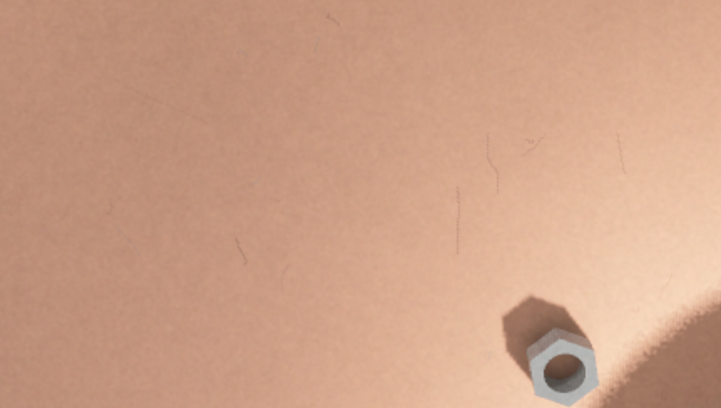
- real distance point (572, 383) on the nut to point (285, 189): 0.069 meters.
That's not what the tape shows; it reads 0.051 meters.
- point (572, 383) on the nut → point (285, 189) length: 0.051 meters.
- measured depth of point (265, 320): 0.167 meters.
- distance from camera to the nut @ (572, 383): 0.165 meters.
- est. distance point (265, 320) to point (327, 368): 0.012 meters.
